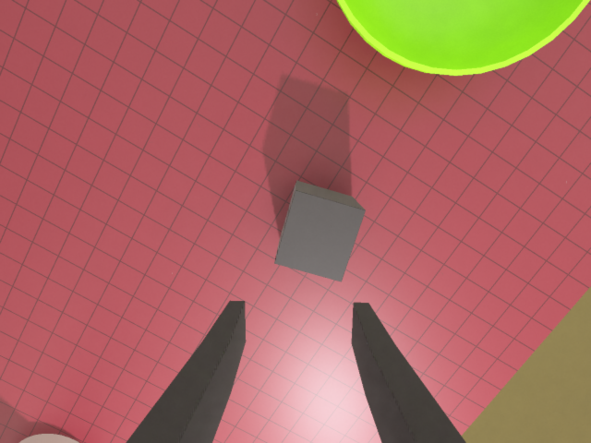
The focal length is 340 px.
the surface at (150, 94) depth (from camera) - 25 cm
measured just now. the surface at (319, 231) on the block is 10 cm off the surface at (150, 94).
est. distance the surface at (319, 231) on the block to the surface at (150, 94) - 10 cm
